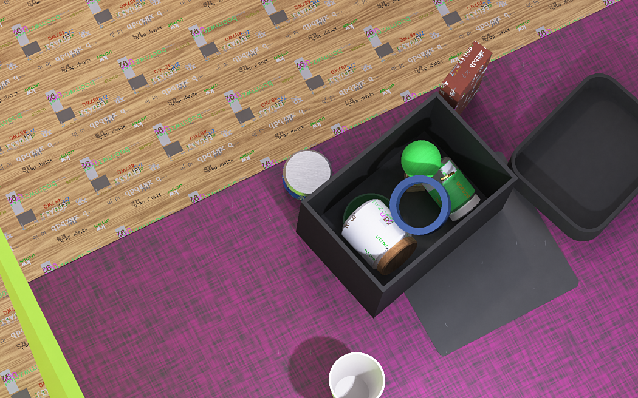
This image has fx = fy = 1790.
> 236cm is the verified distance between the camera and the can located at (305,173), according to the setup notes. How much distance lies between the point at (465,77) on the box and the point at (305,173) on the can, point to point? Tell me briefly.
Straight line: 25cm.
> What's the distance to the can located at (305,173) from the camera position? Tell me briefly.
236cm.
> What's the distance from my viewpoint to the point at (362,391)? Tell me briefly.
230cm from the camera.
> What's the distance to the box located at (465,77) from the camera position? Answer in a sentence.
It's 229cm away.
